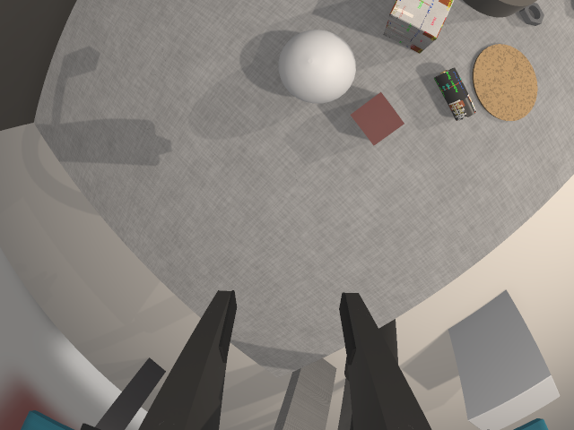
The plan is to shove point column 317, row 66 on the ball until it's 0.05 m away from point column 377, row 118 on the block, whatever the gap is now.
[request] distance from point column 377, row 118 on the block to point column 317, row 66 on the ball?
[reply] Around 0.076 m
